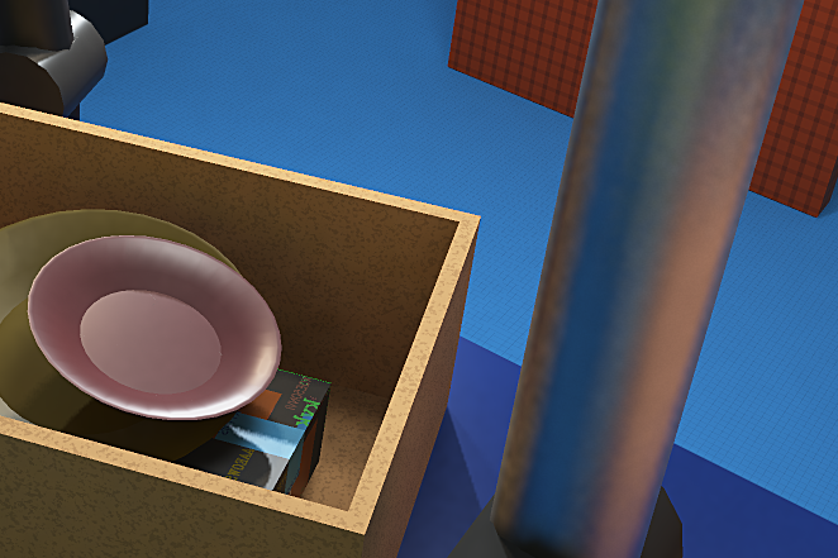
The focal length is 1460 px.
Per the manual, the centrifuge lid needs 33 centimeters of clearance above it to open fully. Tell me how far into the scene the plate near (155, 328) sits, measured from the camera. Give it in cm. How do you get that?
True size ≈ 15.8 cm
Opposite edges: (29, 292), (279, 363)
Size in pixels = sqrt((279 - 29)^2 + (363 - 292)^2) = 260 px
Depth = focal length * true size / size in pixels = 1460 * 15.8 / 260 = 88.7 cm
